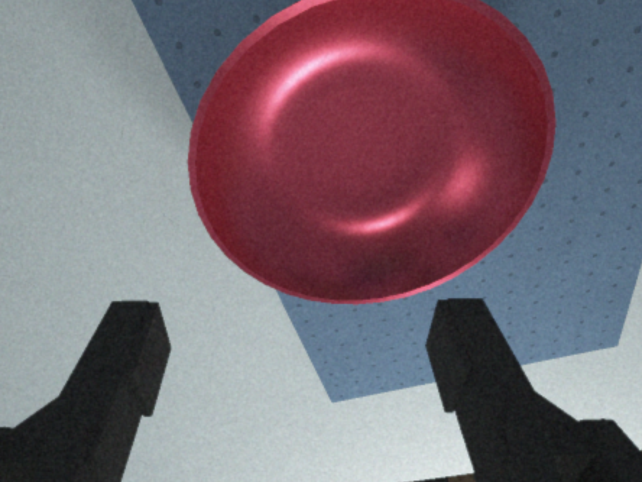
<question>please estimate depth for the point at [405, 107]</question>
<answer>7.5 in</answer>
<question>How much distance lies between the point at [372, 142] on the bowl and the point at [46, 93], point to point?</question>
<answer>5.6 in</answer>
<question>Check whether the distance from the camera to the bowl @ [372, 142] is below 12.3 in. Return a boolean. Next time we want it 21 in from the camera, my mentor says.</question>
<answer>True</answer>
